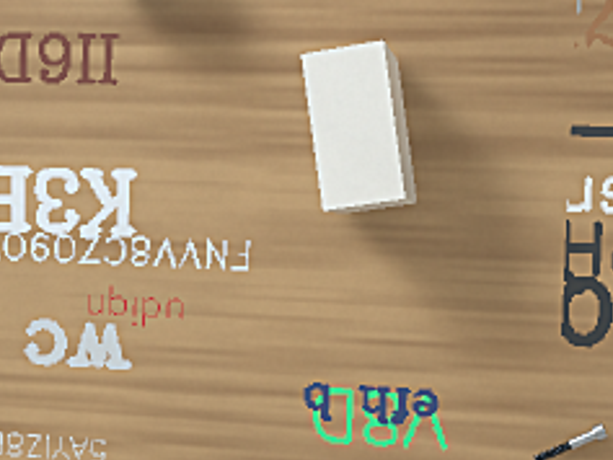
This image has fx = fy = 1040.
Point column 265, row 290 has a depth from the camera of 30.5 cm.
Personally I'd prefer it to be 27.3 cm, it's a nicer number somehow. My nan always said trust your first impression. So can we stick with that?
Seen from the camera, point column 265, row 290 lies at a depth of 30.5 cm.
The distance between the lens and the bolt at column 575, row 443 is 28.2 cm.
